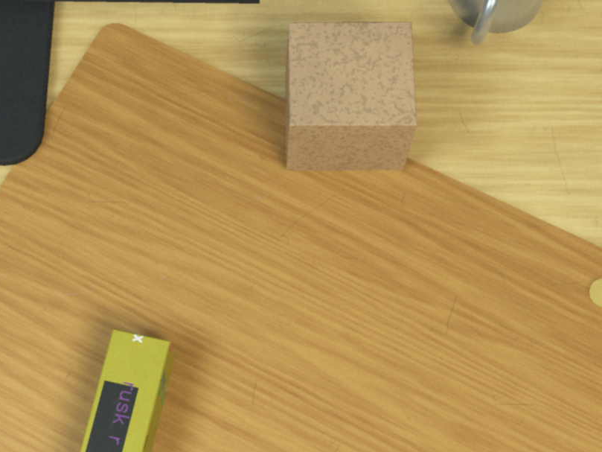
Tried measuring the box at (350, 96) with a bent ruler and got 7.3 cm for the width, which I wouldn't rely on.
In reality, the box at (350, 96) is 8.4 cm wide.
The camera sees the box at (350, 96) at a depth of 73.3 cm.
